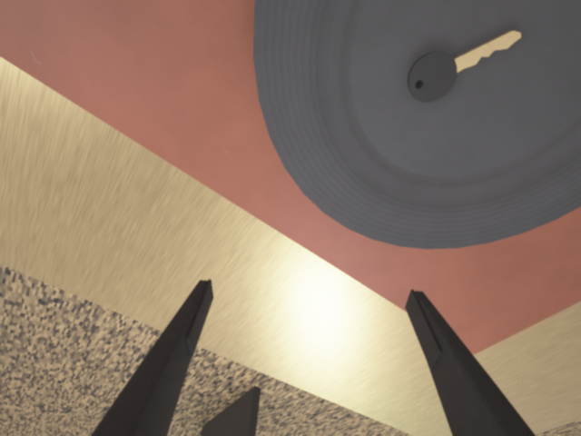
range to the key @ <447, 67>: 137mm
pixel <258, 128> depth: 162mm
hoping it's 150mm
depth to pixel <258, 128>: 162mm
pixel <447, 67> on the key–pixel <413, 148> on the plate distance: 42mm
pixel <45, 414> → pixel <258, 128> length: 2527mm
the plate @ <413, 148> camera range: 162mm
